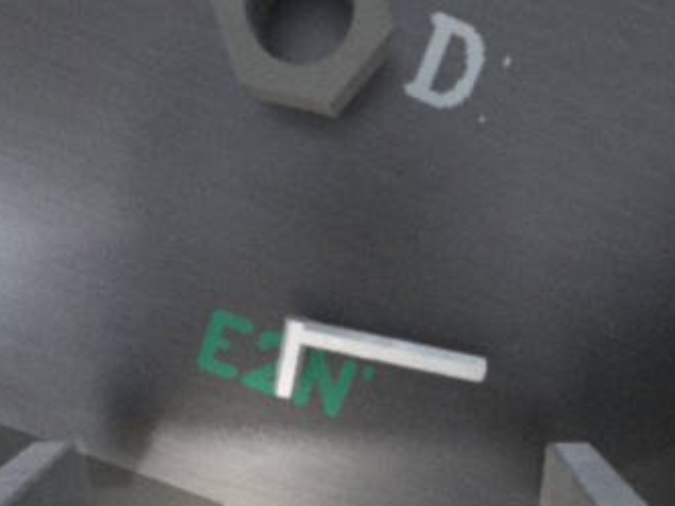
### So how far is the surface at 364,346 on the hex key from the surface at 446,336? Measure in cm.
Roughly 1.8 centimeters in a straight line.

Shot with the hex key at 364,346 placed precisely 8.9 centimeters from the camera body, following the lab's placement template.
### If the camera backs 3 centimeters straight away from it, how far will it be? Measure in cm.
That comes to 11.9 centimeters.

